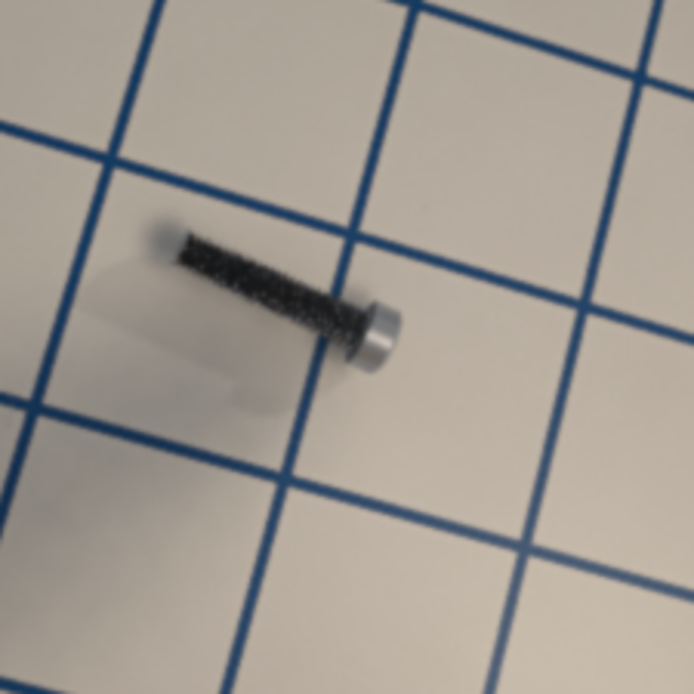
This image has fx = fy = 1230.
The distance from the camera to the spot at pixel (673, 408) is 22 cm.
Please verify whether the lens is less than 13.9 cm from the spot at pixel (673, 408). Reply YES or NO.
NO

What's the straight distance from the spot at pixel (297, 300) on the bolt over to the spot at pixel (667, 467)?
Roughly 7.2 cm

